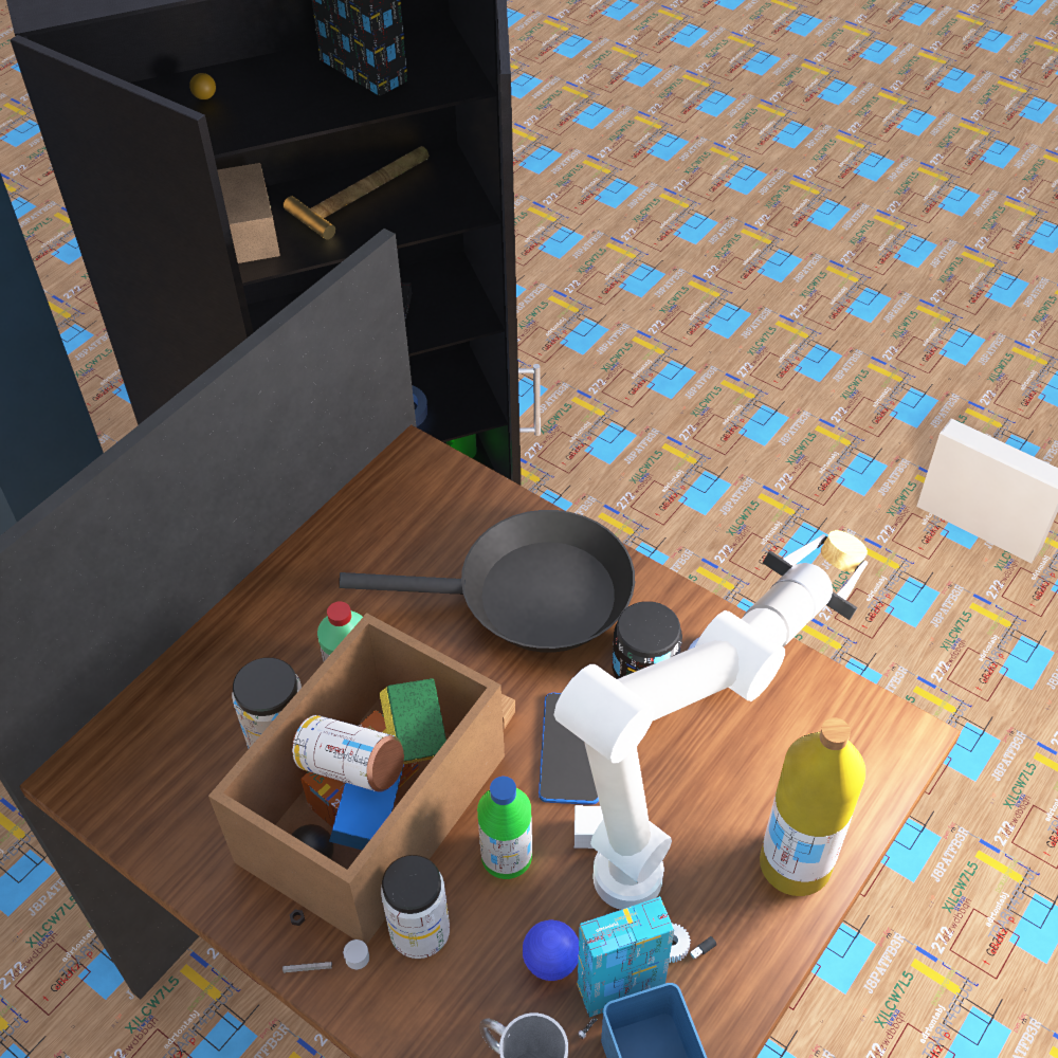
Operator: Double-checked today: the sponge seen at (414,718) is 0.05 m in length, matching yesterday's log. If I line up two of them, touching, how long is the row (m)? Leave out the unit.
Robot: 0.1
